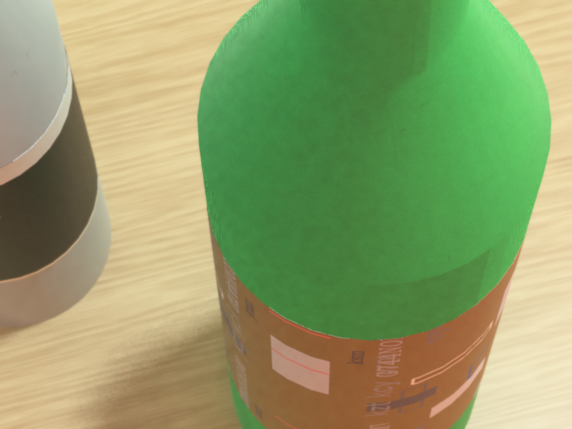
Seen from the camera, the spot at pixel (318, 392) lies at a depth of 0.452 m.
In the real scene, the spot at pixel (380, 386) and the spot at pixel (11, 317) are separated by 0.161 m, point to point.
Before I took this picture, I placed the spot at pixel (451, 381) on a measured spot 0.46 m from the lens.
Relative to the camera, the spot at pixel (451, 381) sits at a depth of 0.46 m.
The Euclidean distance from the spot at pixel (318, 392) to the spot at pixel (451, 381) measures 0.035 m.
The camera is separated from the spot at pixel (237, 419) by 0.554 m.
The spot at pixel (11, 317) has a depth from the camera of 0.558 m.
